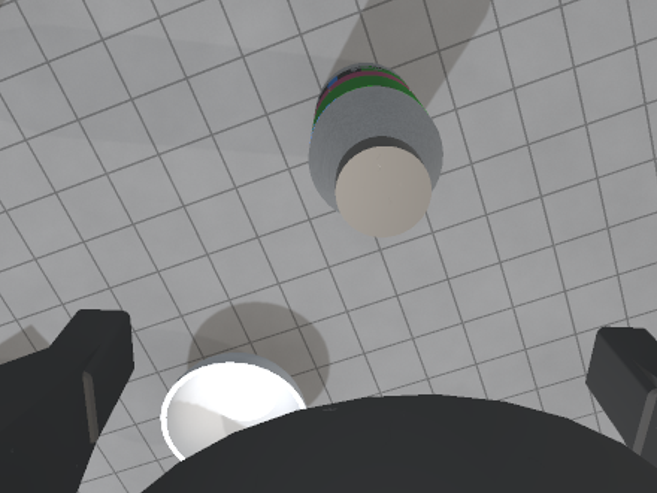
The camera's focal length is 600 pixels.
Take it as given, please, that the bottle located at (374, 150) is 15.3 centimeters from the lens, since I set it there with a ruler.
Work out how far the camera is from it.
15.3 centimeters.

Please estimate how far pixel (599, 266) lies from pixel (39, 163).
Approximately 26 centimeters.

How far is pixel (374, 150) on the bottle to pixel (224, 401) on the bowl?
Approximately 20.1 centimeters.

